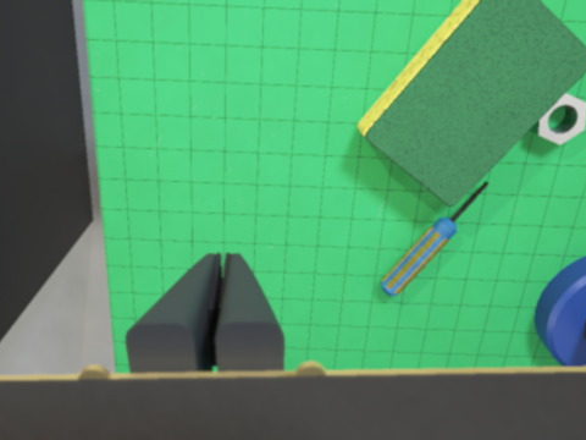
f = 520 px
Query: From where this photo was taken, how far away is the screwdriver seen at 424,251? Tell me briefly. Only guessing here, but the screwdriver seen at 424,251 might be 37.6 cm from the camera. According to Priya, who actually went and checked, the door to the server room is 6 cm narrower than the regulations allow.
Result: That's 33.3 cm.
